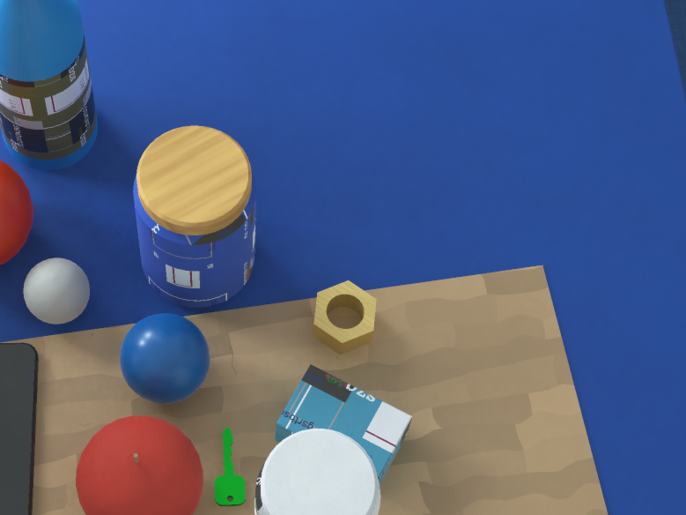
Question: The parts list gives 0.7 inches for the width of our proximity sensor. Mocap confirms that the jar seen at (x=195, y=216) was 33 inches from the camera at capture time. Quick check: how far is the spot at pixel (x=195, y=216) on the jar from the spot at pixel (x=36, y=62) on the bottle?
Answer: Roughly 4.8 inches

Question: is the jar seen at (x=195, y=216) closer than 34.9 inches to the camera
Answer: Yes

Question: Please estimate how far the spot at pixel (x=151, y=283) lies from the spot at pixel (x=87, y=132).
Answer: Roughly 4 inches

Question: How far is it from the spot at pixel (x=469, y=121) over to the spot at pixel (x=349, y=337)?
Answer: Roughly 6.7 inches

